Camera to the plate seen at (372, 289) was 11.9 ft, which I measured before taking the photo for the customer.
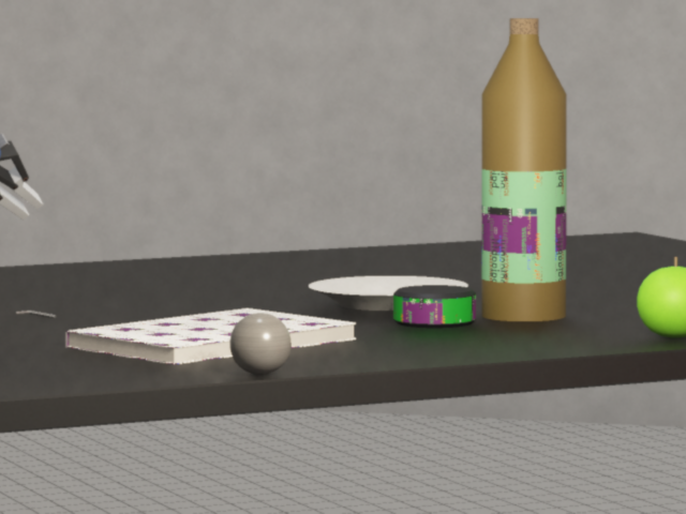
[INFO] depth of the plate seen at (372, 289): 11.9 ft
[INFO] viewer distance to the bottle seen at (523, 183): 11.1 ft
